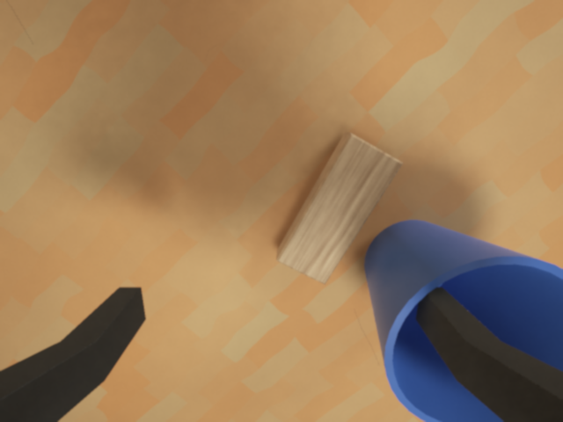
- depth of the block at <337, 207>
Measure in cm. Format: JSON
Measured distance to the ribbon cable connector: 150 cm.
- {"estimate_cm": 16.1}
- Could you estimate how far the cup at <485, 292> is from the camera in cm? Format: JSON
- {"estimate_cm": 15.8}
